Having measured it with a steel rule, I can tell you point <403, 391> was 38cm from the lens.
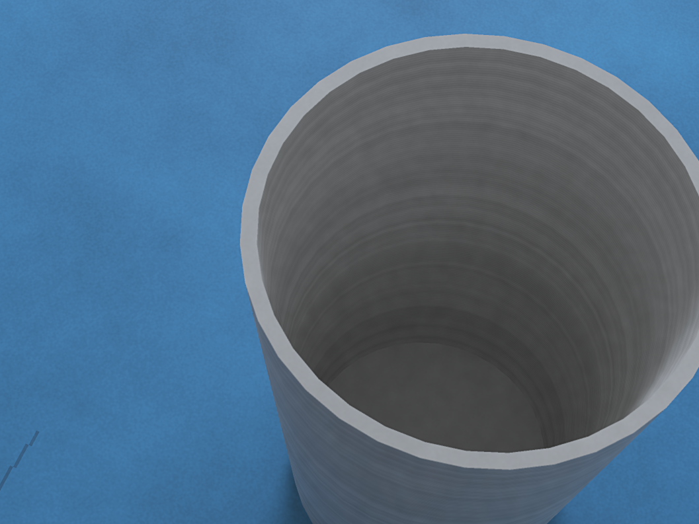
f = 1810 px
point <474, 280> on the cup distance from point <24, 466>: 10cm
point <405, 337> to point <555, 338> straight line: 3.7cm
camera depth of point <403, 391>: 38cm
